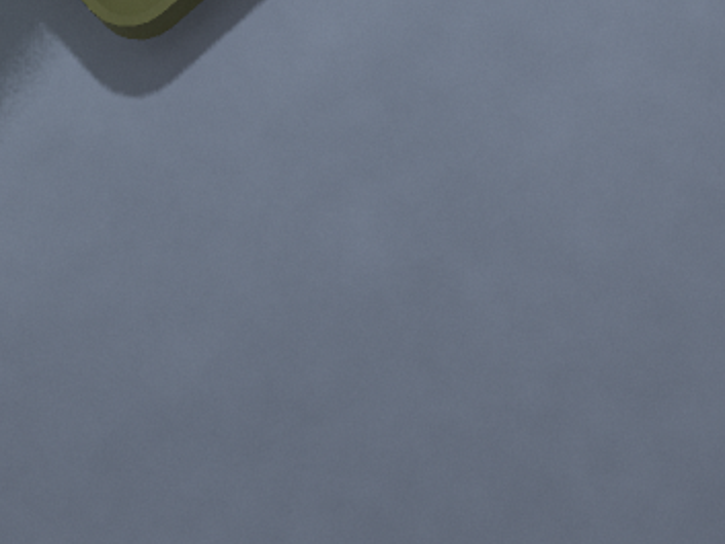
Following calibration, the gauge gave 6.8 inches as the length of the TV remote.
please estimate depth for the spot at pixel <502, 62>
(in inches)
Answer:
32.4
